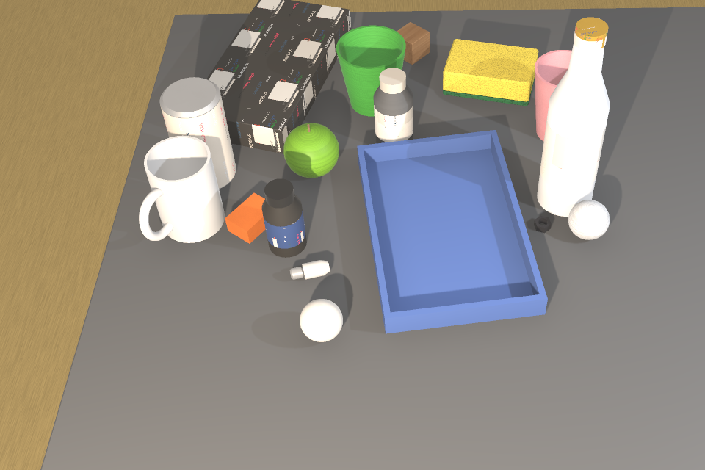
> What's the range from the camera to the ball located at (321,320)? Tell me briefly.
91.5 centimeters.
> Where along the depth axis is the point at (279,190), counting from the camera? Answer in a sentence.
Its depth is about 96.8 centimeters.
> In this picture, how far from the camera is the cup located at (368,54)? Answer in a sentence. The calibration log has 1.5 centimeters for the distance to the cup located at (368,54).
Roughly 116.6 centimeters. The 1.5 centimeters figure must have the wrong number or unit.
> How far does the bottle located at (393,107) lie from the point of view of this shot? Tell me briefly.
Somewhere near 106.7 centimeters.
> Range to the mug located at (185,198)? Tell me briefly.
Approximately 99 centimeters.
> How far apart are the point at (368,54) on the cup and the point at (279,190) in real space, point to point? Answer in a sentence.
I'd say 28.2 centimeters.
